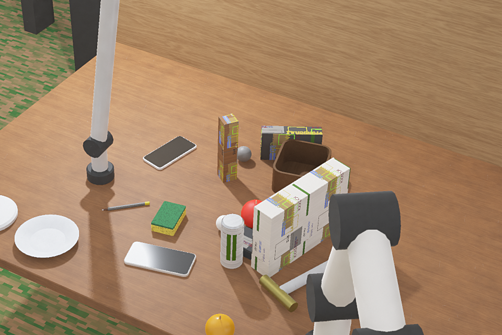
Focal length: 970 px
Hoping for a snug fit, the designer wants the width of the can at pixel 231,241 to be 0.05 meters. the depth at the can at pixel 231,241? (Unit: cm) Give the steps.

Actual size ≈ 5.1 cm
Edge pixels: (220, 241), (242, 241)
Apparent size = 242 − 220 = 22 px
Depth = focal length × actual size ÷ apparent size = 970 × 5.1 ÷ 22 = 224.9 cm
